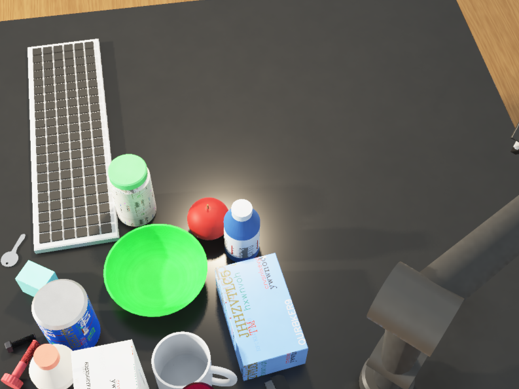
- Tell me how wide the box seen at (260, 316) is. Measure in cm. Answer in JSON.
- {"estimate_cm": 9.6}
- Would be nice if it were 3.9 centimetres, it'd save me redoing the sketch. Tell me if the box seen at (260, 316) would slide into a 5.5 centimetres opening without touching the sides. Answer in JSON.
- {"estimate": false}
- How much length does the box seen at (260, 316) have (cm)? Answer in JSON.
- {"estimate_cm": 16.3}
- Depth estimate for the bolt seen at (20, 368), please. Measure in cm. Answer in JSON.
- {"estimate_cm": 100.4}
